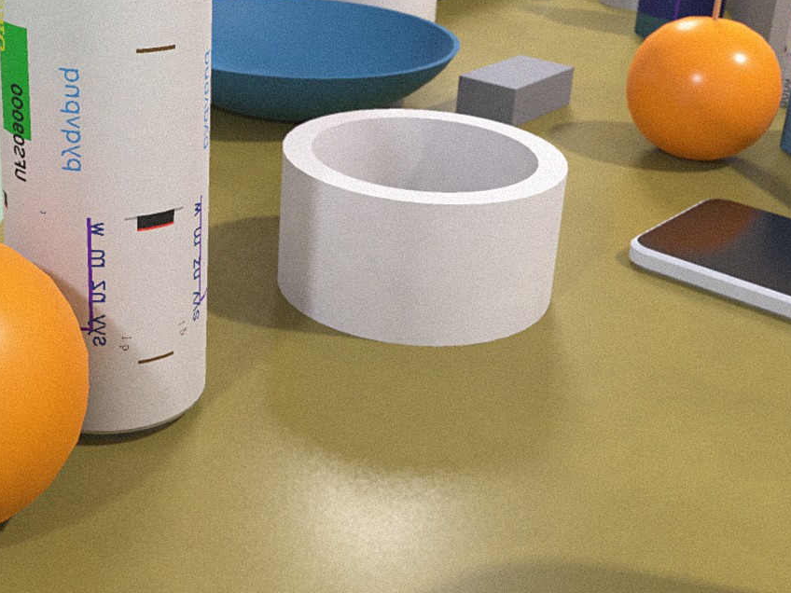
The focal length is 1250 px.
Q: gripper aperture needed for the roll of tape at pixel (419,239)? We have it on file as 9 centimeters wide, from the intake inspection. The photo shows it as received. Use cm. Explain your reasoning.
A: Actual span = 9.0 cm, as given
So the width is 9.0 cm.
